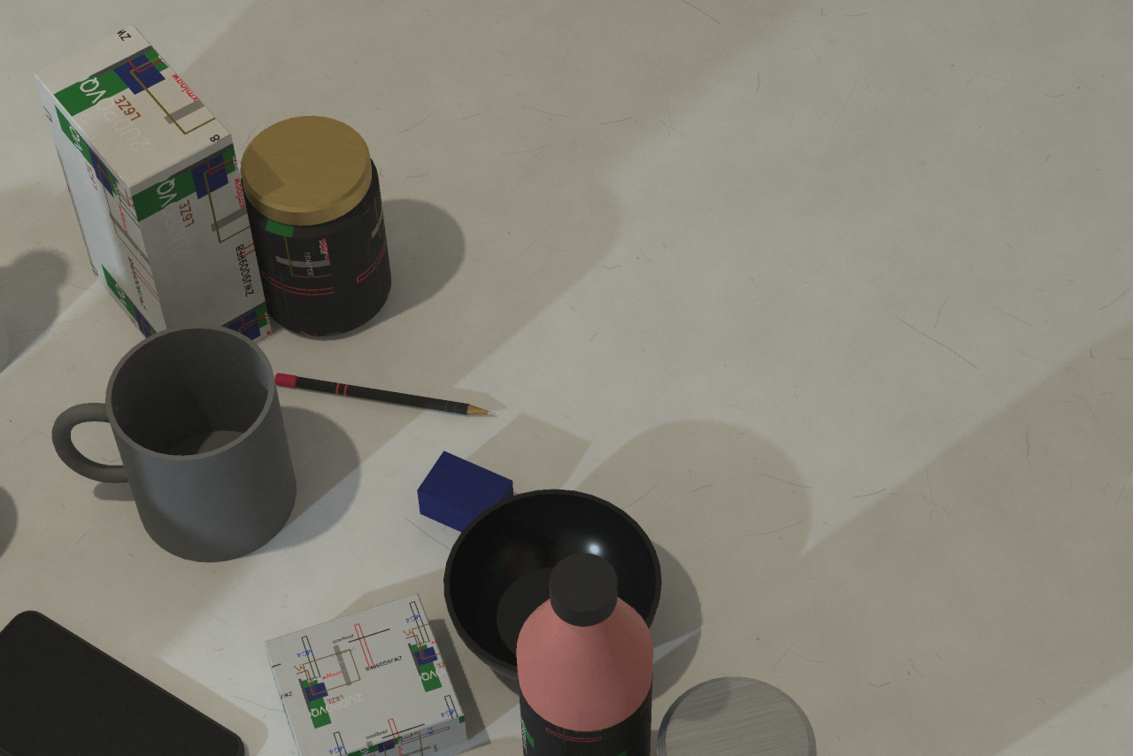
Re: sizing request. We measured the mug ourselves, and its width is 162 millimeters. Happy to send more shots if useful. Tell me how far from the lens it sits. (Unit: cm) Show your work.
Real size = 16.2 cm (given)
Edges: (120, 360), (278, 532)
Size in pixels = sqrt((278 - 120)**2 + (532 - 360)**2) = 234 px
Focal length ~ 2200 px
Depth = focal length * real size / size in pixels = 2200 * 16.2 / 234 = 152.3 cm
